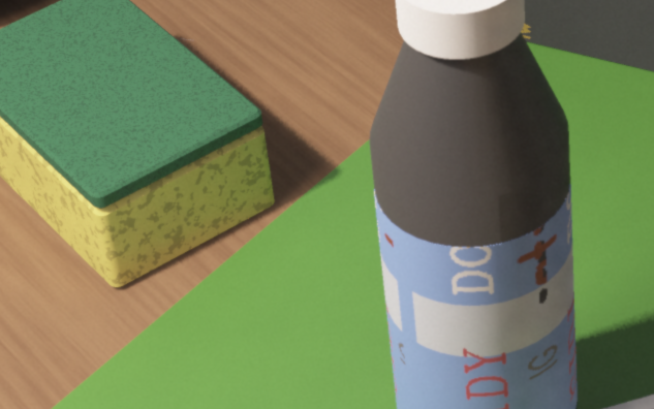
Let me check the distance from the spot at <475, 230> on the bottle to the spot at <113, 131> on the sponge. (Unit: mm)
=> 173 mm.
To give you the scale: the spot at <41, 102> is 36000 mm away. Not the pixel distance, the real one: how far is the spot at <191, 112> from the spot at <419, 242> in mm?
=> 153 mm.
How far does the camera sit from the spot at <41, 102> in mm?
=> That 36000 mm doesn't fit this picture. I'd estimate 703 mm.
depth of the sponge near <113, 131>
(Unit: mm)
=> 689 mm.
